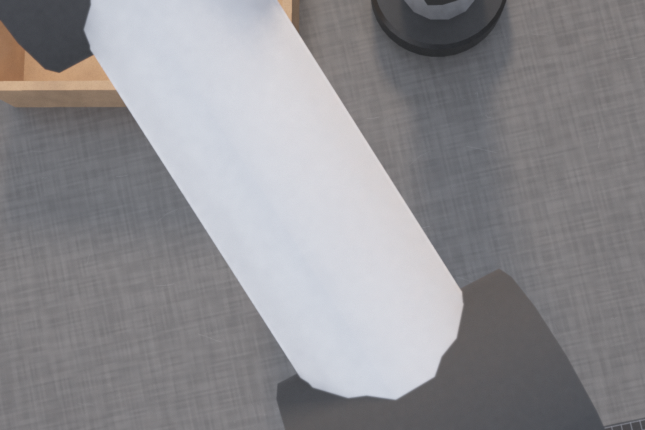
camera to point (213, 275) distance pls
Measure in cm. 89.5
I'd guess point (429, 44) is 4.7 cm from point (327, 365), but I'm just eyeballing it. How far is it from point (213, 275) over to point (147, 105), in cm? 61.3
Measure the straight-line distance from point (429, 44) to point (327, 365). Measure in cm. 62.7
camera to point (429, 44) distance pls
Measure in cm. 86.8
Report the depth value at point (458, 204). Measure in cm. 88.5
